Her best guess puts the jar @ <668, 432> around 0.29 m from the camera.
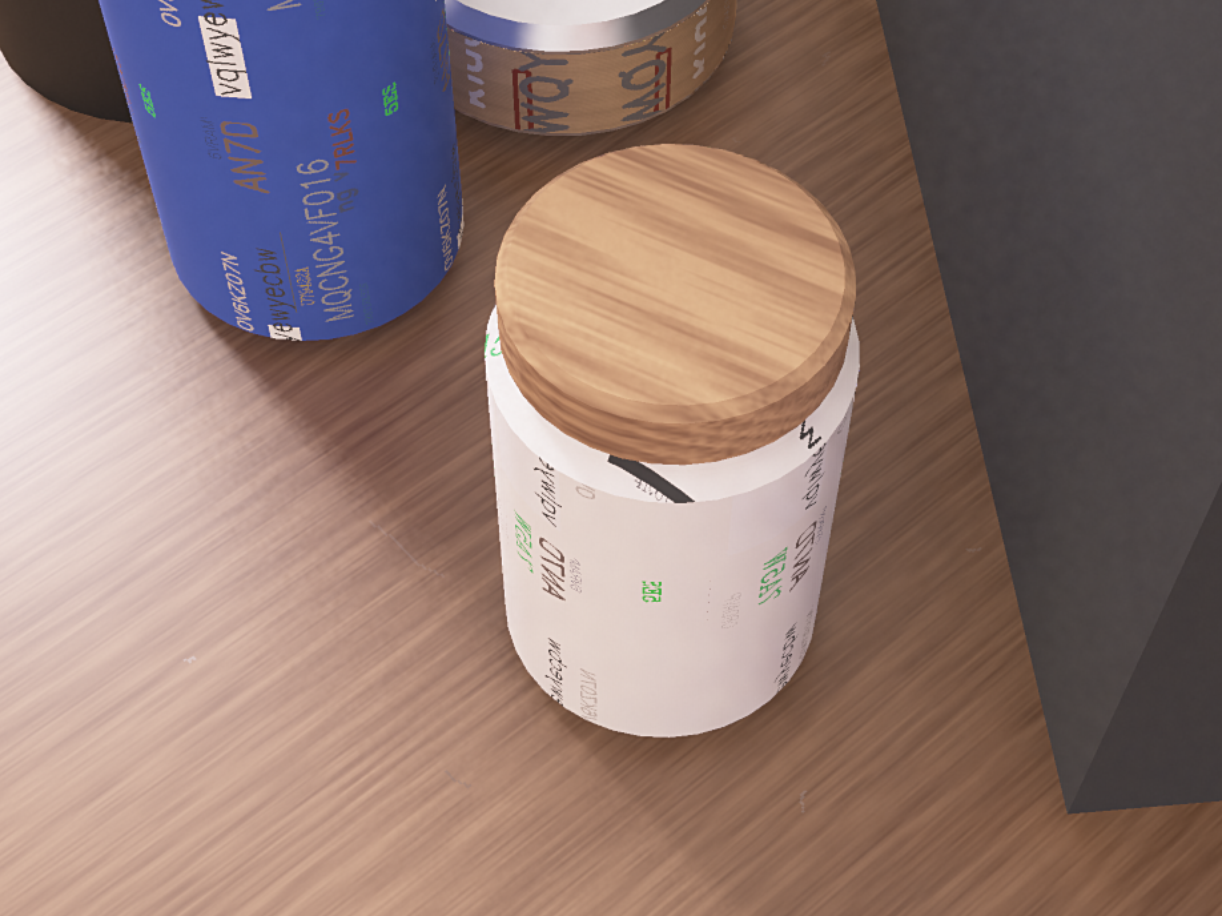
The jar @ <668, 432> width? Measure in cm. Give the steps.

Distance from the camera ≈ 33.0 cm
Edges: (493, 449), (847, 431)
Span in pixels = √((847 − 493)² + (449 − 431)²) = 354 px
Focal length ≈ 2000 px
Physical span = distance from the camera × span in pixels ÷ focal length = 33.0 × 354 ÷ 2000 = 5.8 cm
